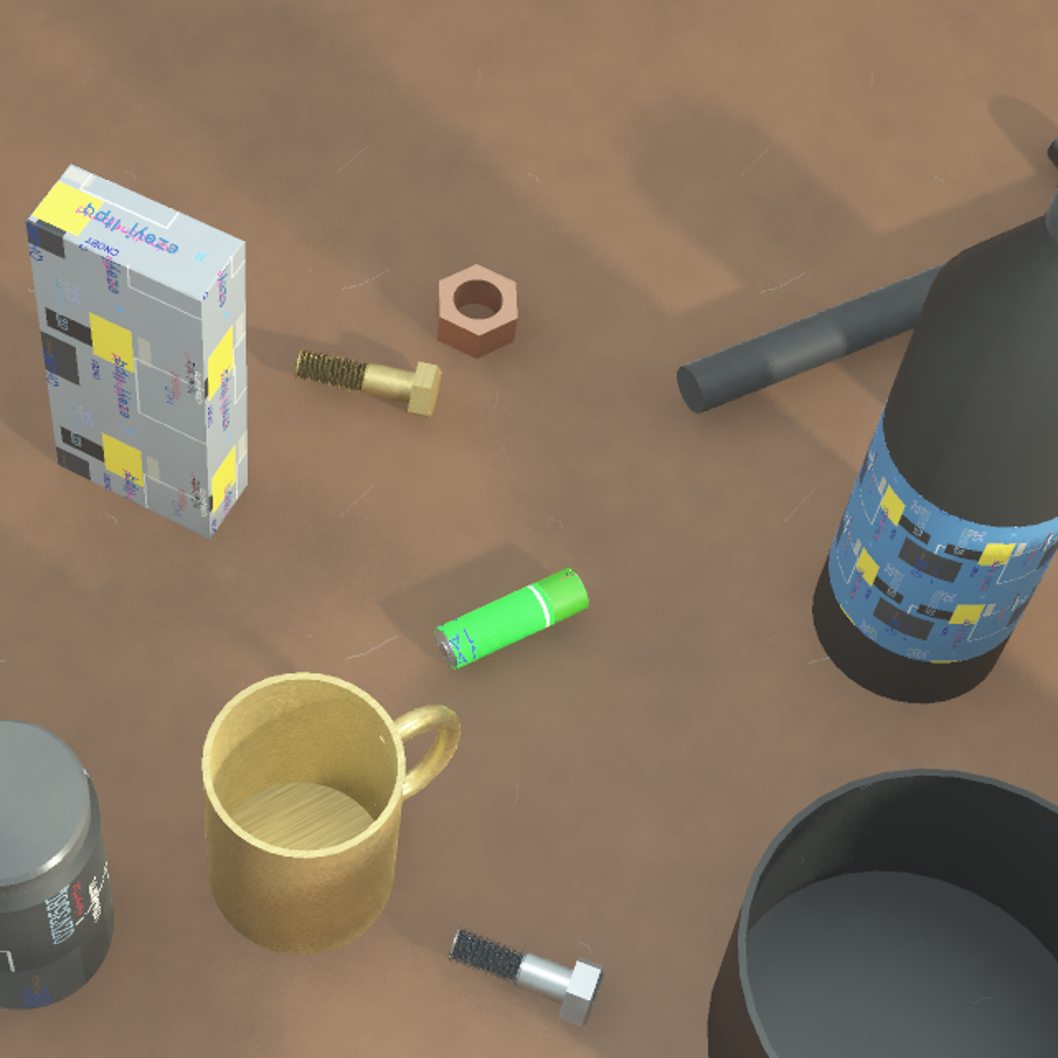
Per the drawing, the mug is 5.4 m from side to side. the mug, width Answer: 5.4 m can't be right. It looks like about 0.087 m.
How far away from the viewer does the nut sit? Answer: Around 1.214 m
